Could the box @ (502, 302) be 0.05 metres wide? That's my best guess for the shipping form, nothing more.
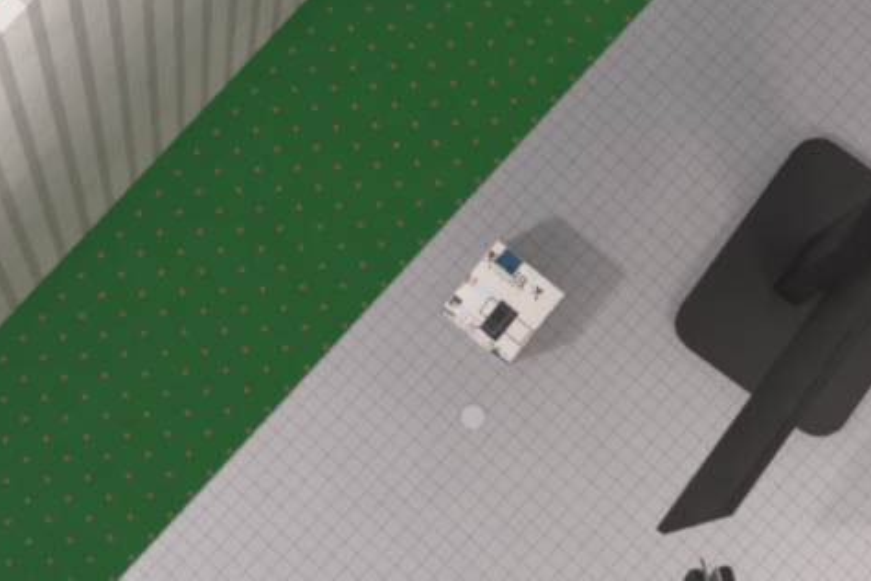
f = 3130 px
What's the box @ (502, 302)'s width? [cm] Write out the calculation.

Distance: about 262.2 cm
Opposite edges: (468, 275), (536, 329)
Size in pixels = sqrt((536 - 468)^2 + (329 - 275)^2) = 87 px
Actual size = distance * size in pixels / focal length = 262.2 * 87 / 3130 = 7.3 cm
